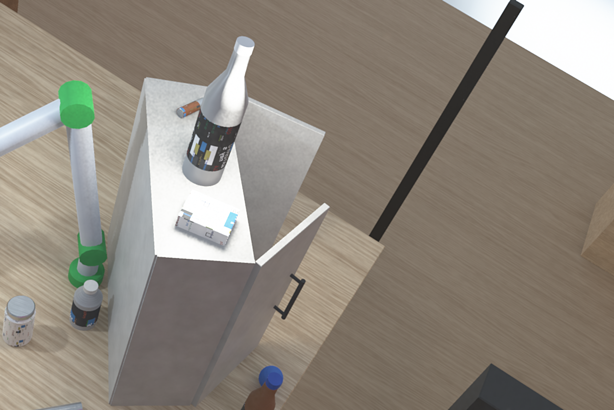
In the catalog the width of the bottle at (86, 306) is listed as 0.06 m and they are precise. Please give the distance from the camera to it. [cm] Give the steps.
True span = 6.0 cm (your figure)
Edge pixels: (72, 301), (99, 308)
Apparent span = √((99 − 72)² + (308 − 301)²) = 28 px
Focal length ≈ 750 px
Depth = focal length × true span / apparent span = 750 × 6.0 / 28 = 160.7 cm
